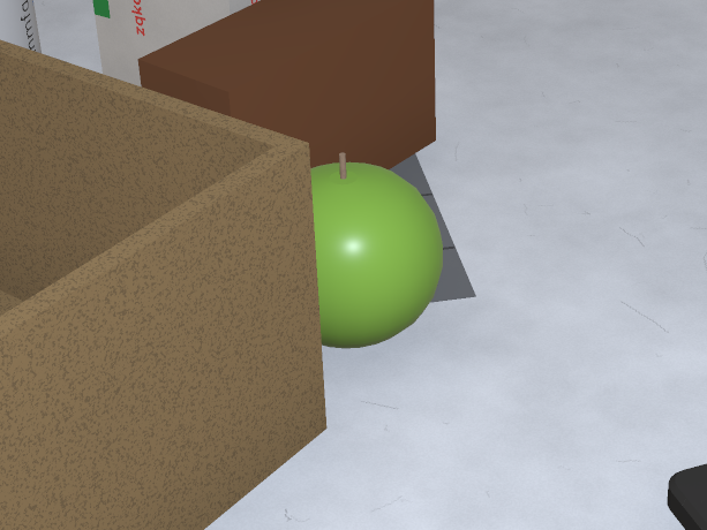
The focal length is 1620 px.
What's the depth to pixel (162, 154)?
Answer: 22.6 inches or so.
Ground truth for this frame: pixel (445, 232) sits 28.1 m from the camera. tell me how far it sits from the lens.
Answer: It looks closer to 28.1 inches, so I'd double-check that 28.1 m.
